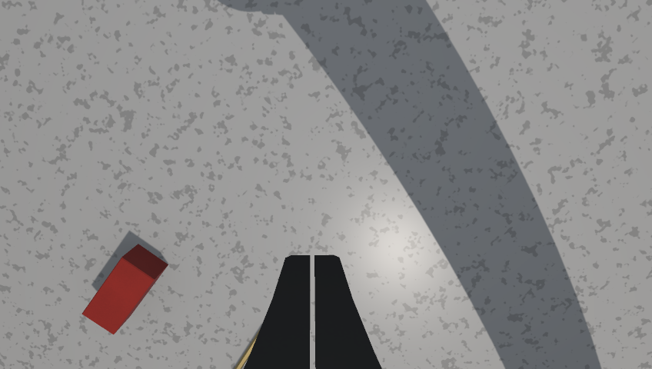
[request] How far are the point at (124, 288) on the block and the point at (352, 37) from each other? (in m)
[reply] 0.229
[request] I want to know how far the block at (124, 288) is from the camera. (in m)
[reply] 0.286
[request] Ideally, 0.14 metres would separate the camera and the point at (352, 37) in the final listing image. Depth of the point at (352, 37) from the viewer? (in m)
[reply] 0.266
